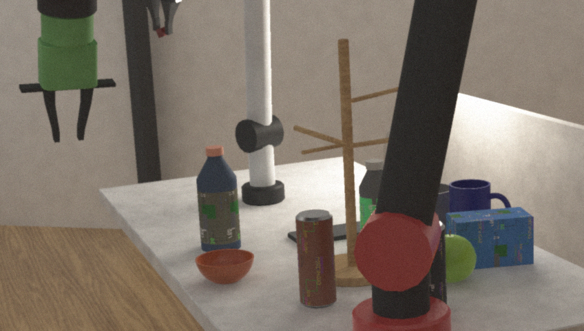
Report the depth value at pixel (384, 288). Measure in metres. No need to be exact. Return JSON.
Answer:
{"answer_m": 1.4}
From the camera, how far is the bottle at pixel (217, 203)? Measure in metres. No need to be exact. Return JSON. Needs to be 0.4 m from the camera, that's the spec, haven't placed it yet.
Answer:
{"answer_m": 1.8}
